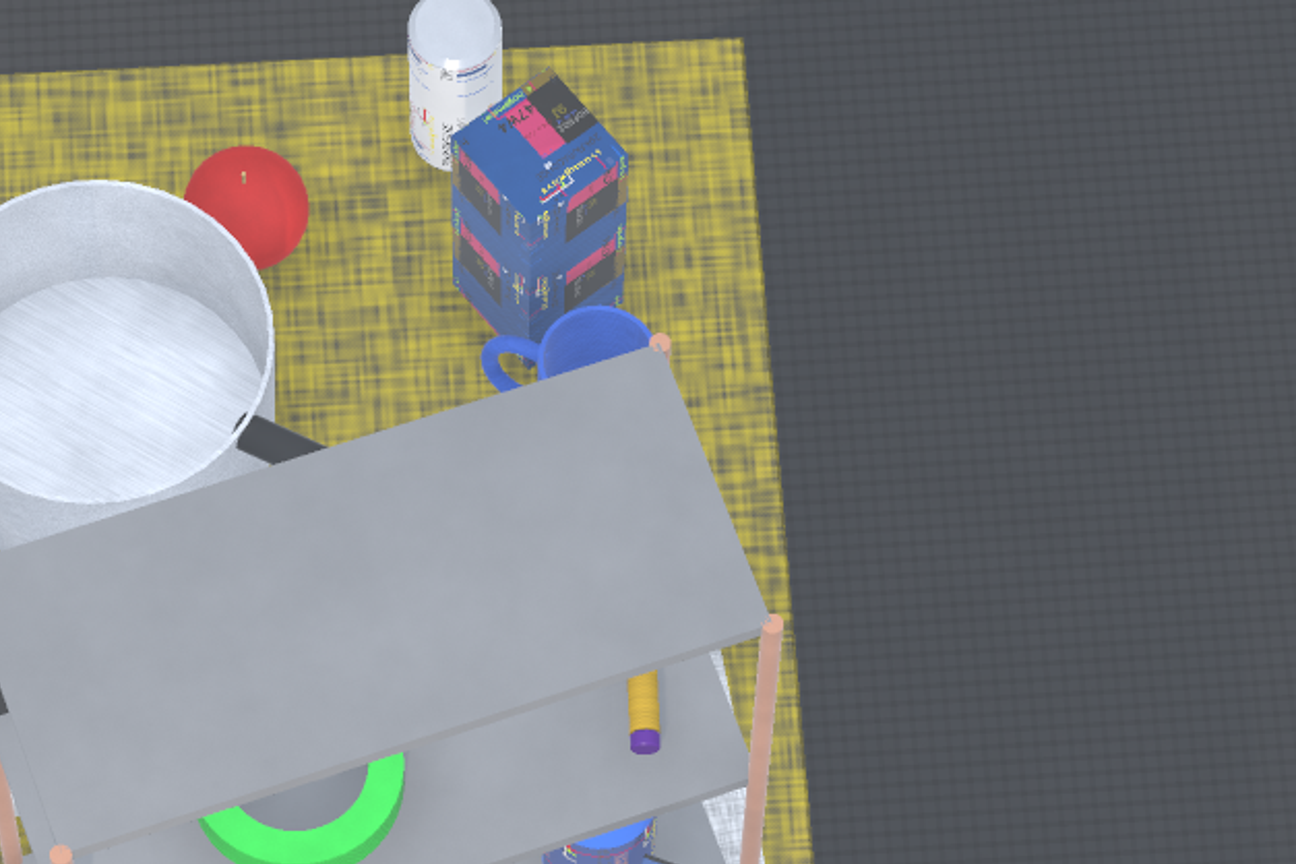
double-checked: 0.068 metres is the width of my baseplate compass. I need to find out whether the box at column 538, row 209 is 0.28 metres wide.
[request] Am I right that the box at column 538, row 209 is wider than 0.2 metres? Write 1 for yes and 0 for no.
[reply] 0
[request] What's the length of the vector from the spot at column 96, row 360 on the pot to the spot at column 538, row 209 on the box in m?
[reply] 0.31 metres
